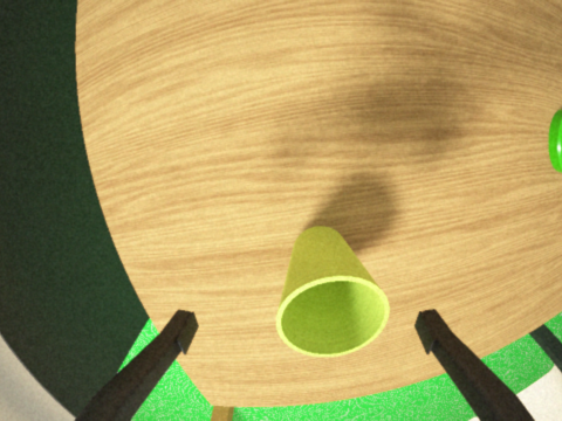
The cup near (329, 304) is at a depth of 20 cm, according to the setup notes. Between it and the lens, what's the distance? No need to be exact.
The stated value is 20 cm.

